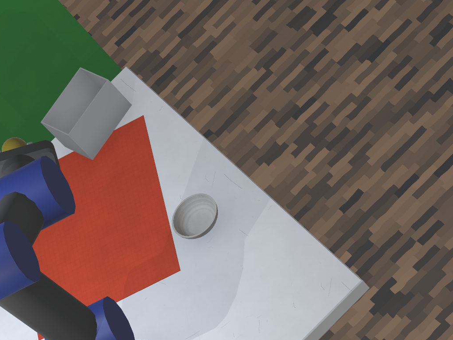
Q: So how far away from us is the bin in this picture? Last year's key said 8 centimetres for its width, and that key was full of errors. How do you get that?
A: Real span ≈ 11.3 cm
Edge pixels: (60, 94), (112, 131)
Apparent span = √((112 − 60)² + (131 − 94)²) = 64 px
Focal length ≈ 2280 px
Distance = focal length × real span / apparent span = 2280 × 11.3 / 64 = 402.6 cm
